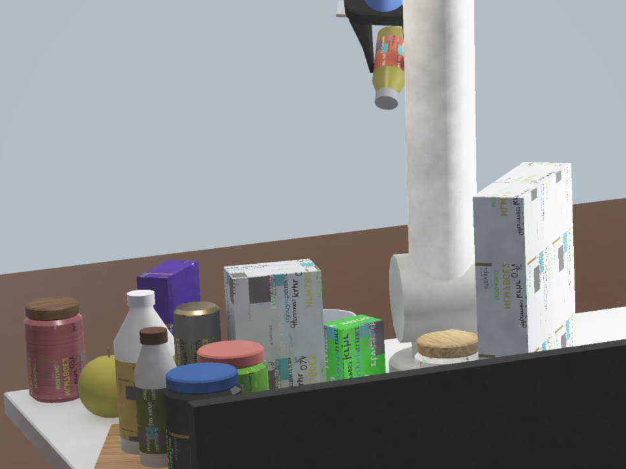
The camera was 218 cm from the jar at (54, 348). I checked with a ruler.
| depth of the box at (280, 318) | 207 cm |
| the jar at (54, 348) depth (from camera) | 218 cm |
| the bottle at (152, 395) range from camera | 197 cm |
